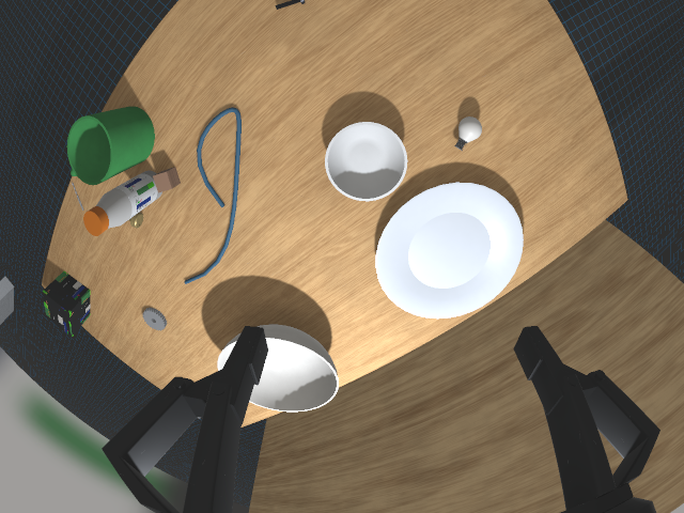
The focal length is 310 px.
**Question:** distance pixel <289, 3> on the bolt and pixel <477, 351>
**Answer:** The distance is about 620 mm.

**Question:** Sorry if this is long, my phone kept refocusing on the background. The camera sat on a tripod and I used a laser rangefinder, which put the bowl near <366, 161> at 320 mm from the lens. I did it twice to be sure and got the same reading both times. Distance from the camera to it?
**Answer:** The depth is 320 mm.

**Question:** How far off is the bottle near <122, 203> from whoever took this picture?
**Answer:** Depth: 263 mm.

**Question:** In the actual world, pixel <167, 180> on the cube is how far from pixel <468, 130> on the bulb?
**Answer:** It comes to 338 mm.

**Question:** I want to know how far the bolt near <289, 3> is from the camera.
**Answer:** It's 231 mm away.

